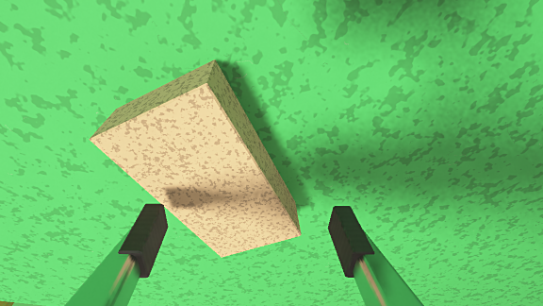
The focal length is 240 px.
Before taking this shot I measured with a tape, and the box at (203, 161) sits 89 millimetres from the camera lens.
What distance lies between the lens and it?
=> 89 millimetres
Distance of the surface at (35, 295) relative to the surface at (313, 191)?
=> 258 millimetres
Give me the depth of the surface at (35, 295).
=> 199 millimetres
